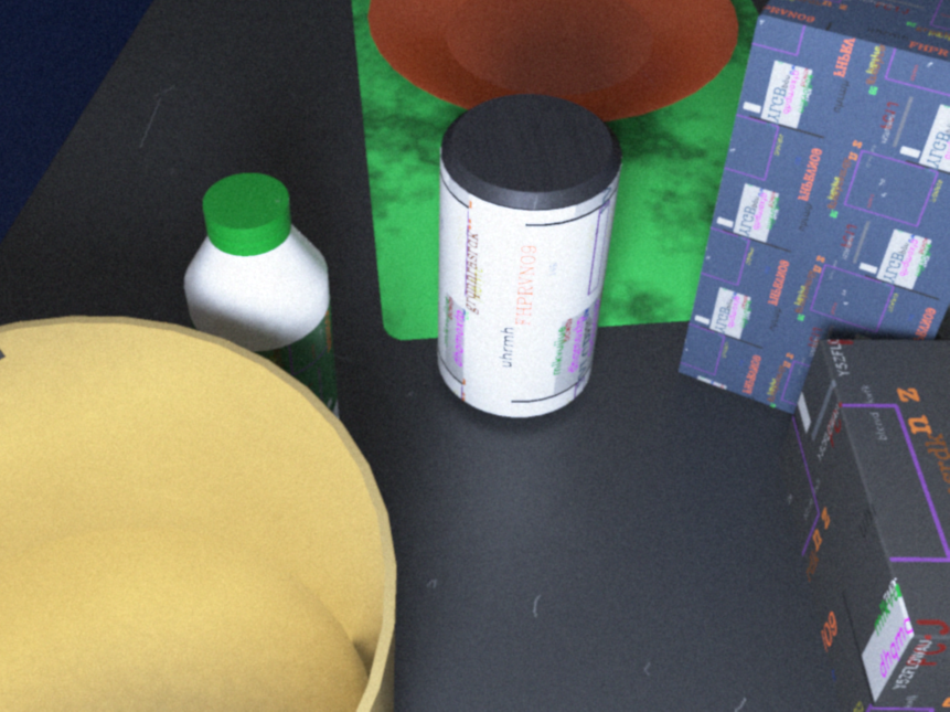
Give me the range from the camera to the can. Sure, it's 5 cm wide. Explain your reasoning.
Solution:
True span ≈ 5.0 cm (given)
Opposite edges: (439, 254), (606, 258)
Span in pixels = sqrt((606 - 439)^2 + (258 - 254)^2) = 167 px
Focal length ≈ 1210 px
Distance from the camera = focal length * true span / span in pixels = 1210 * 5.0 / 167 = 36.2 cm
